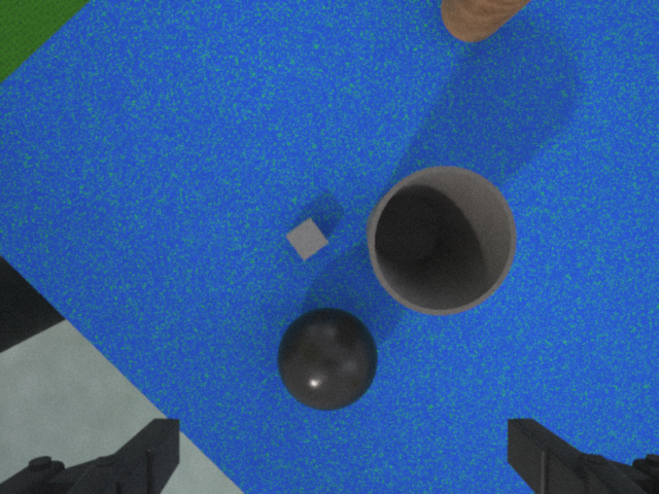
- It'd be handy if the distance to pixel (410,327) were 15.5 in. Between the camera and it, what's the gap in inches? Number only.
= 13.1
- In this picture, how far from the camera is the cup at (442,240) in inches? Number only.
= 12.3
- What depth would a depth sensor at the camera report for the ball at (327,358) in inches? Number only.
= 10.4
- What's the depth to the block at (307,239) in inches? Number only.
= 11.8
